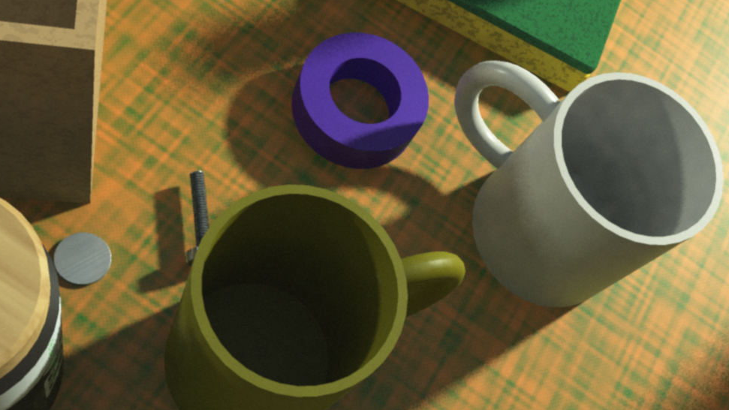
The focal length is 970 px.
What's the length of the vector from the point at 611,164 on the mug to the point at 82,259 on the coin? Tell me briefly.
Looks like 22.6 cm.
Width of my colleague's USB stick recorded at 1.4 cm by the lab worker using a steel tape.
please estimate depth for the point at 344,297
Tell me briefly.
Roughly 35.2 cm.
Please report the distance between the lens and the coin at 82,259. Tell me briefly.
37.5 cm from the camera.
